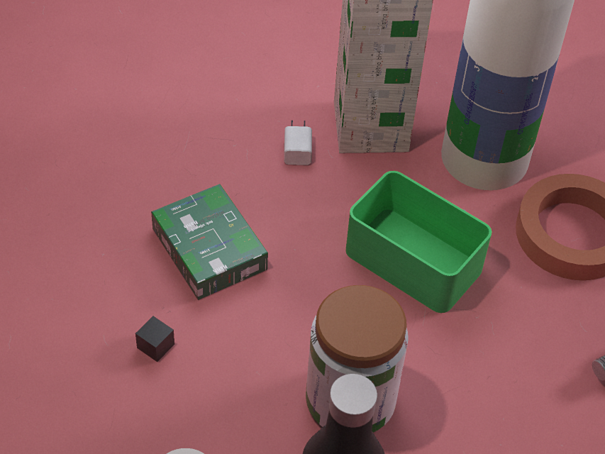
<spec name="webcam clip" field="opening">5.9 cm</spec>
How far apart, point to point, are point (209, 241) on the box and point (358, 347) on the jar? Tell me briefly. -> From point (209, 241) on the box to point (358, 347) on the jar it is 23.1 cm.
